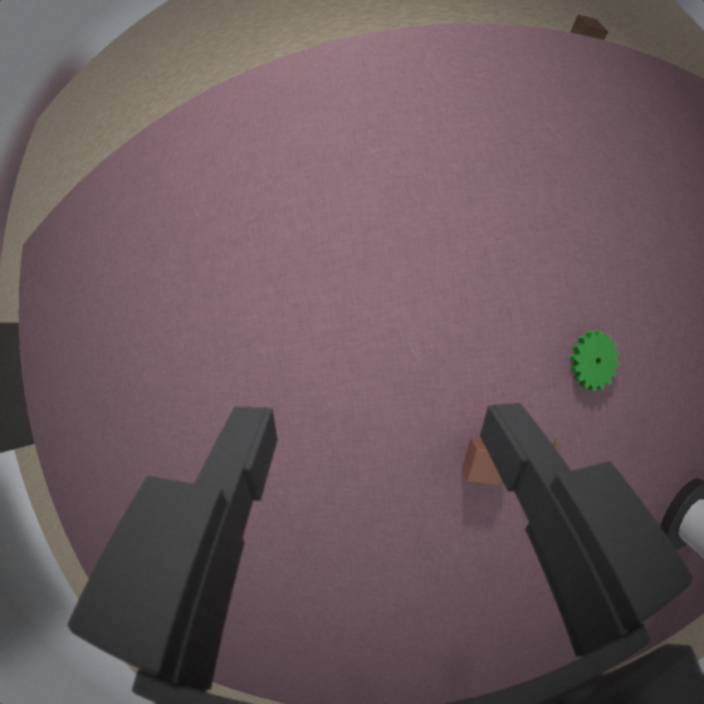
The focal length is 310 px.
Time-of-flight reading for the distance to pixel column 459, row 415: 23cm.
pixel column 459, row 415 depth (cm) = 23
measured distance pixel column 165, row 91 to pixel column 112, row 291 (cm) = 216.9
